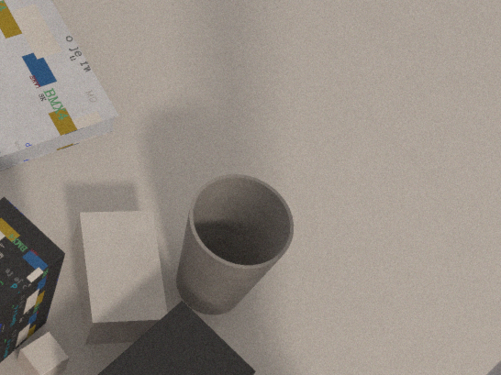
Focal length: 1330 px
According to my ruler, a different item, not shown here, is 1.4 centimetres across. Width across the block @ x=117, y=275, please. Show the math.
Depth ≈ 109.2 cm
Endpoints: (78, 280), (161, 271)
Size in pixels = √((161 - 78)² + (280 - 271)²) = 83 px
Actual size = depth × size in pixels / focal length = 109.2 × 83 / 1330 = 6.8 cm
